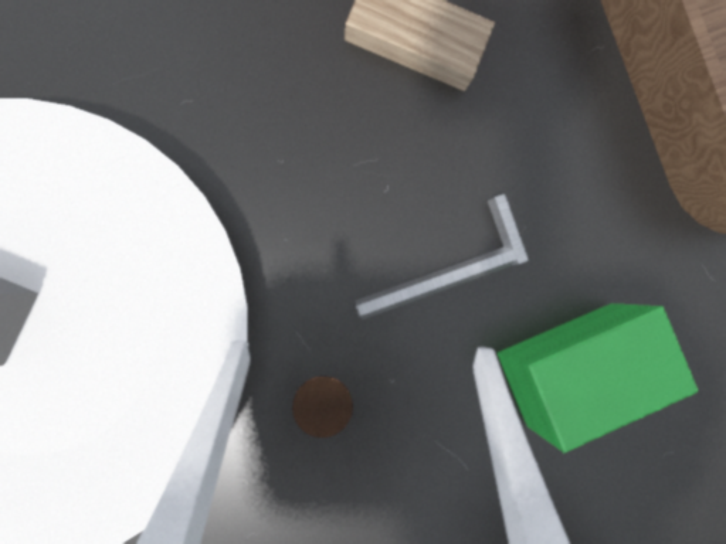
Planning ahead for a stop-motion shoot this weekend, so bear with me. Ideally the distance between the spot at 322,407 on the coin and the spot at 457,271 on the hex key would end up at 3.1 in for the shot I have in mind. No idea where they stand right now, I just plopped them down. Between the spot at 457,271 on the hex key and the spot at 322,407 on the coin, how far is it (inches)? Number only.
3
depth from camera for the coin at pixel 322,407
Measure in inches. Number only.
7.2
